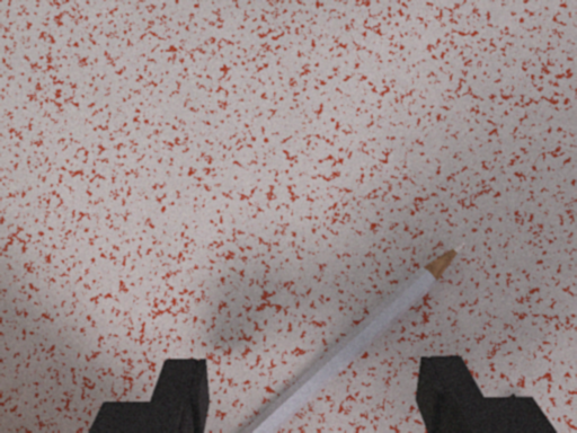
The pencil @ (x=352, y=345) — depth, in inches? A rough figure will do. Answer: 6 in
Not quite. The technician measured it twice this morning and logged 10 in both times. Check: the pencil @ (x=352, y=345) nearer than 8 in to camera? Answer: no
